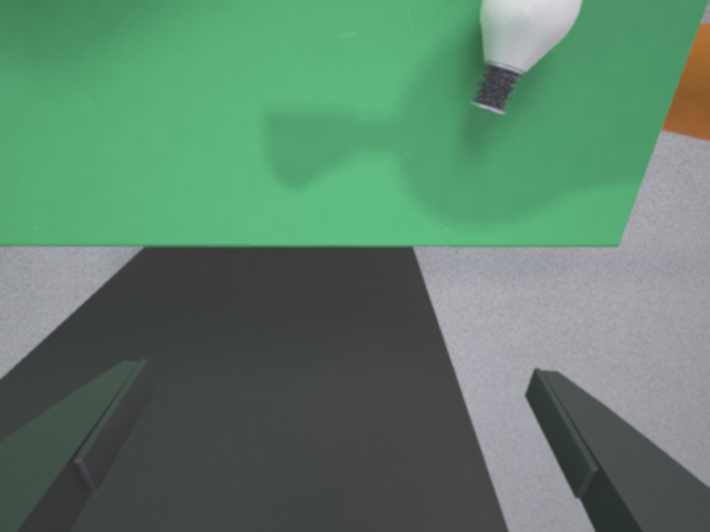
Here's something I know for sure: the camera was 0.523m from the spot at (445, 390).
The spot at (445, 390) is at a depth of 0.523m.
